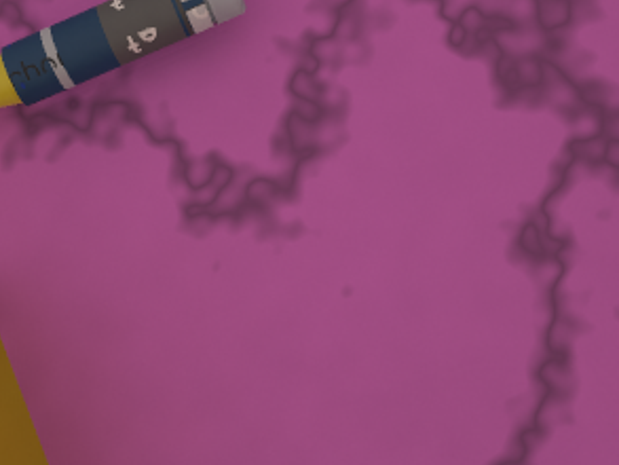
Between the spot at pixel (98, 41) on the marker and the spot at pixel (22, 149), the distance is 3.5 cm.
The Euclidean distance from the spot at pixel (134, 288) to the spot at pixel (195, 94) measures 5 cm.
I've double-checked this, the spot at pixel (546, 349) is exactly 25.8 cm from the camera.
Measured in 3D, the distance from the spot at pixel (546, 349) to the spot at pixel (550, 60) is 6.7 cm.
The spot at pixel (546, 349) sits 25.8 cm from the camera.
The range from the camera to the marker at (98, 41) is 26.7 cm.
